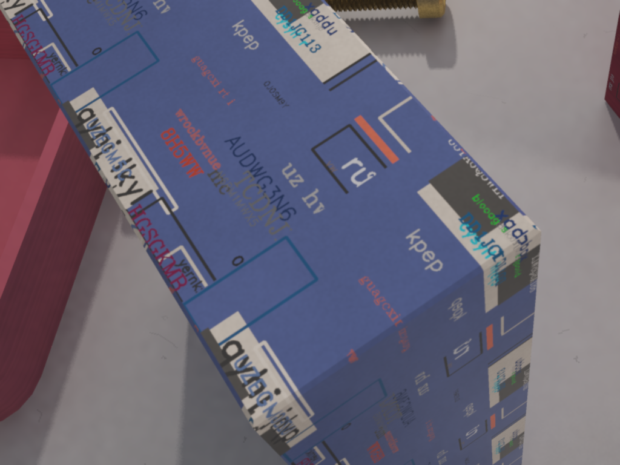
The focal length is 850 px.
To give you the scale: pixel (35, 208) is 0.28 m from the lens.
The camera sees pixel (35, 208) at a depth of 0.28 m.
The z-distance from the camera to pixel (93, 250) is 0.312 m.
